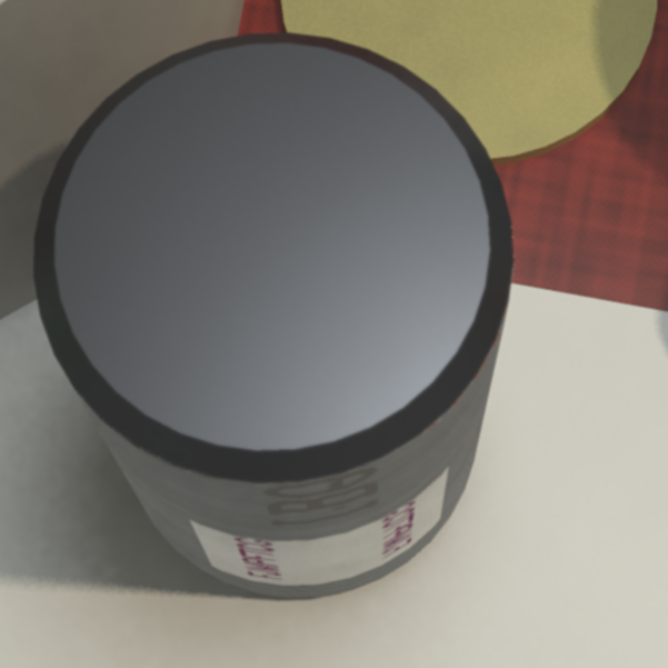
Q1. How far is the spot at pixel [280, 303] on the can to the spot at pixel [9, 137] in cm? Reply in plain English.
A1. It's about 7.5 cm.

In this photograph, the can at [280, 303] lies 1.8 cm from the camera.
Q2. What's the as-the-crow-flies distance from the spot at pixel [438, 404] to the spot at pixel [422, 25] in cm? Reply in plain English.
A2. I'd say 15.6 cm.

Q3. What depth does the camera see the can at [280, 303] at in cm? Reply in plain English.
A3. About 26.4 cm, going by the photo. Is 1.8 cm a typo?

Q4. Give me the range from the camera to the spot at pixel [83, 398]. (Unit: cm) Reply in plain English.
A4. The camera is 26.4 cm from the spot at pixel [83, 398].

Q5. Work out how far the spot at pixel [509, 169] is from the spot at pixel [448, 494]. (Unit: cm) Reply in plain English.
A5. The distance is about 9 cm.

